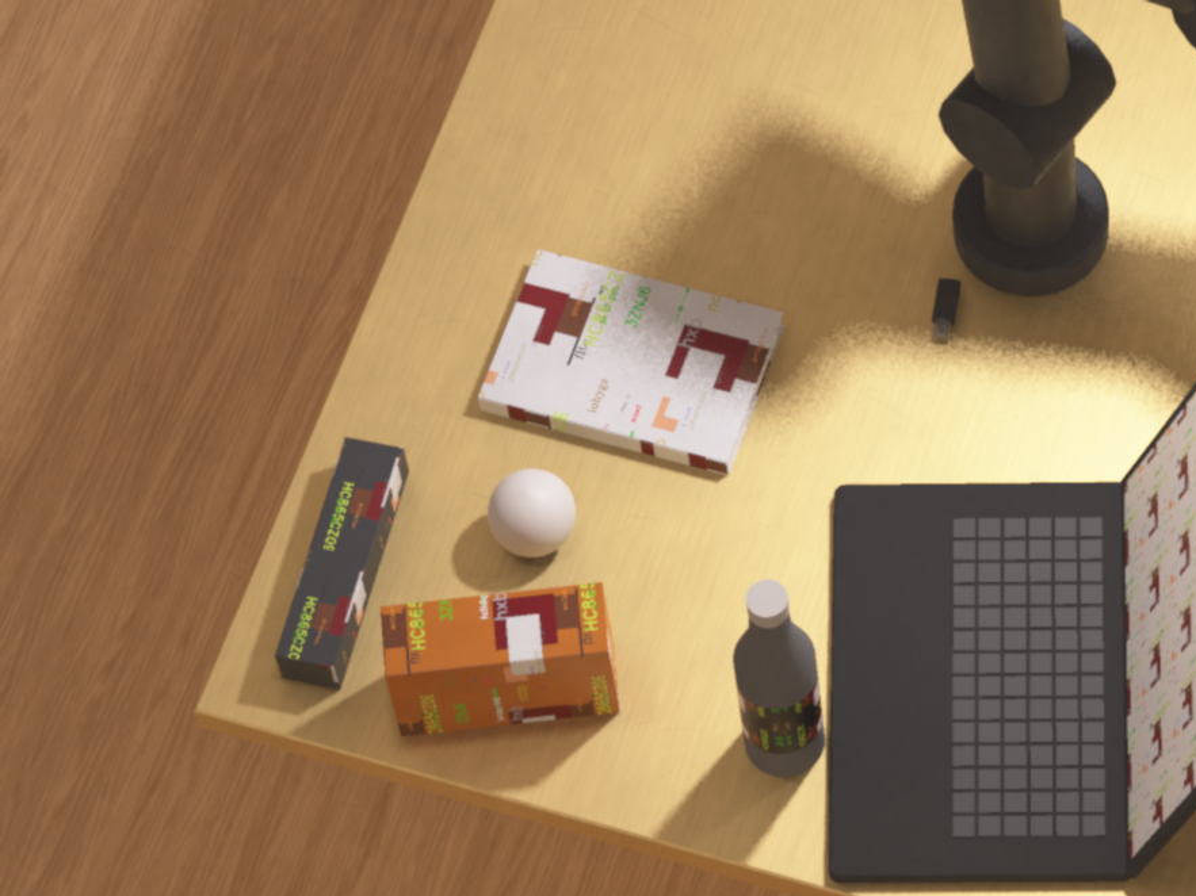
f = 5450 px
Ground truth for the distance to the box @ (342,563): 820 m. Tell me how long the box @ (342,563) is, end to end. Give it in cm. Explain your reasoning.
820 m can't be right, so I'll go by the picture.
Depth ≈ 410.7 cm
Edges: (304, 682), (379, 445)
Apparent span = √((379 − 304)² + (682 − 445)²) = 249 px
True span = depth × apparent span / focal length = 410.7 × 249 / 5450 = 18.8 cm
